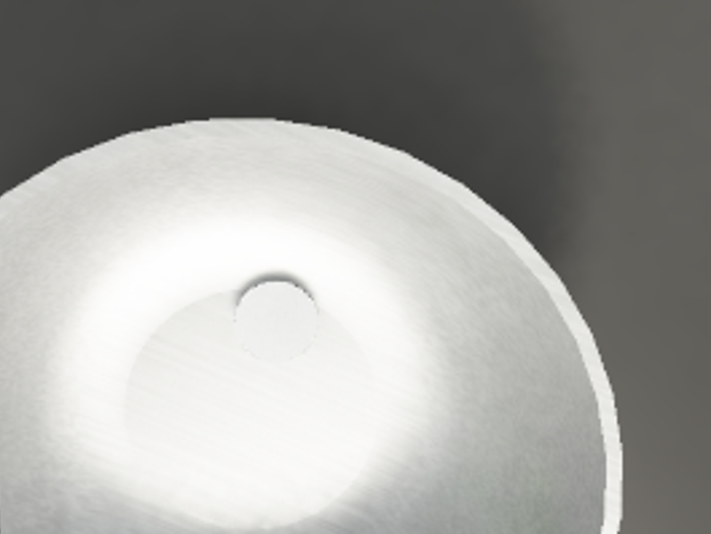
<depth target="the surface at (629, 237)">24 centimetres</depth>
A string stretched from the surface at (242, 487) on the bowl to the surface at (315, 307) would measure 4.8 centimetres.
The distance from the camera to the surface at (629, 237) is 24 centimetres.
